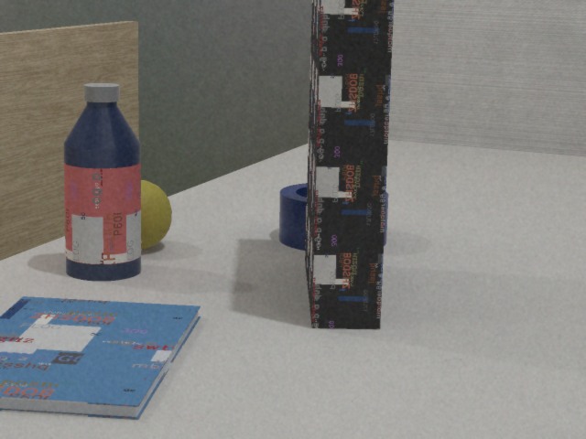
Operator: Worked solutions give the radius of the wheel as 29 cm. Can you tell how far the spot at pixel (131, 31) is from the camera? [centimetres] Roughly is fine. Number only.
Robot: 194
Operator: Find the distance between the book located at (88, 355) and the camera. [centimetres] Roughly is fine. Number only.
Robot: 81
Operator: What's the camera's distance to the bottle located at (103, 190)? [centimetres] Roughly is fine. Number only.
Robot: 100
